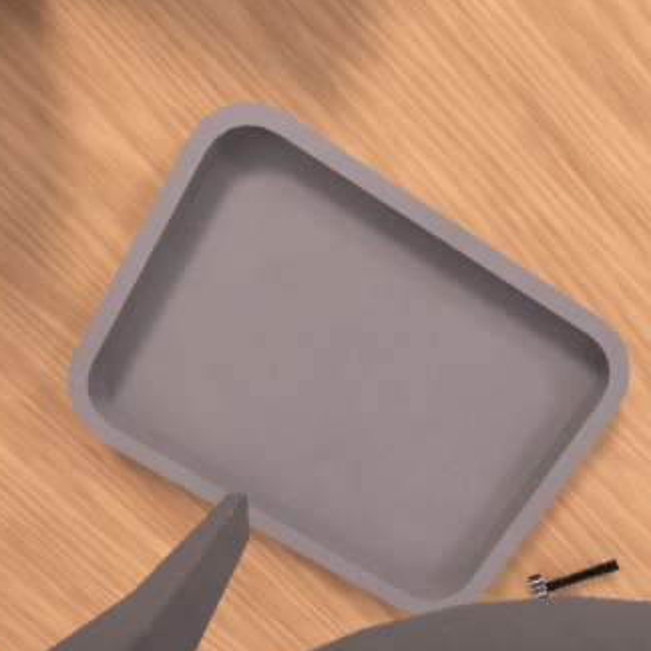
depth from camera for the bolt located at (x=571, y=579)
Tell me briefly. Depth: 23.2cm.
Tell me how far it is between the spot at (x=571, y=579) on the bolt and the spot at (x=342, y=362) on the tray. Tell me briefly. approx 12cm
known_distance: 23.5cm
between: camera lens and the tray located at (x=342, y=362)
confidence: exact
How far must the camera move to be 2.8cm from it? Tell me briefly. That comes to 20.7cm.
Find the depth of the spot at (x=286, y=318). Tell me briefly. 23.5cm from the camera.
